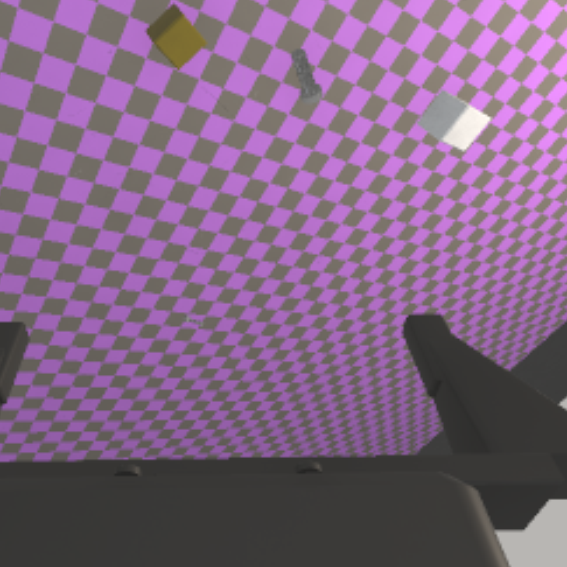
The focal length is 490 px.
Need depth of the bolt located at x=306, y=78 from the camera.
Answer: That's 386 mm.
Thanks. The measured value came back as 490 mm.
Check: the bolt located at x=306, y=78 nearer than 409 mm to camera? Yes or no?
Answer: No
